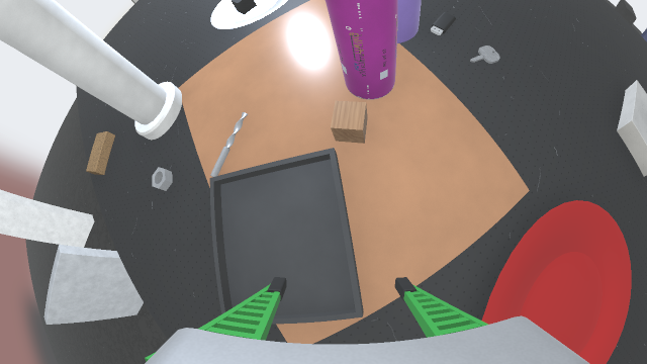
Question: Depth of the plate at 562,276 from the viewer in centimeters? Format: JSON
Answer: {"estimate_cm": 14.9}

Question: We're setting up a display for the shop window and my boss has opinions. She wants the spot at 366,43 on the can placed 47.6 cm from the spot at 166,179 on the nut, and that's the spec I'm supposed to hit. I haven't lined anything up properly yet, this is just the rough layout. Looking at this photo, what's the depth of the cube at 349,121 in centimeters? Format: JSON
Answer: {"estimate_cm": 20.8}

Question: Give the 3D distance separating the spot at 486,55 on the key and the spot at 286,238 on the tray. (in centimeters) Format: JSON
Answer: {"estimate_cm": 30.5}

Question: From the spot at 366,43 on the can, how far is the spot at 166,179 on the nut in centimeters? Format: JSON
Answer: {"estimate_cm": 26.3}

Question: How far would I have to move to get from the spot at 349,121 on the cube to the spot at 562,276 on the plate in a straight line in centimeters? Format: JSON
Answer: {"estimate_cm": 26.4}

